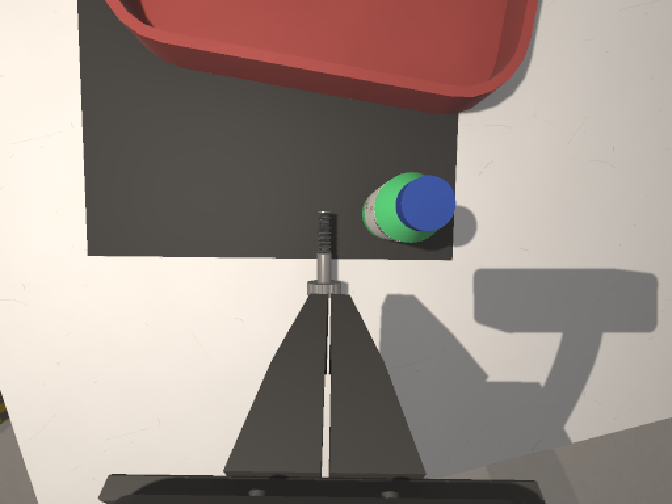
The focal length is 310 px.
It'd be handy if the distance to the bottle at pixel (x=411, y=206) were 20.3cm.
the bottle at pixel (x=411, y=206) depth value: 16.8cm.
